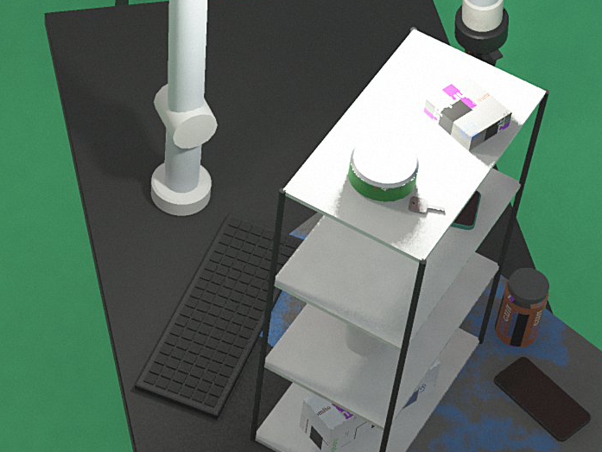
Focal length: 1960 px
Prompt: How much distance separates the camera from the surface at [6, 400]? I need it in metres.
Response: Around 3.74 metres

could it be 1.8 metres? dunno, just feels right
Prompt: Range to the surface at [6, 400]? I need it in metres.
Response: Around 3.74 metres

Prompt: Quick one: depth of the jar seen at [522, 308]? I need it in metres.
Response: Around 2.88 metres

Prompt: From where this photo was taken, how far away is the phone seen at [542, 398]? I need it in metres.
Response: Around 2.89 metres

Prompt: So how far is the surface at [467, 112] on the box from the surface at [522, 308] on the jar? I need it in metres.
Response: Around 0.5 metres

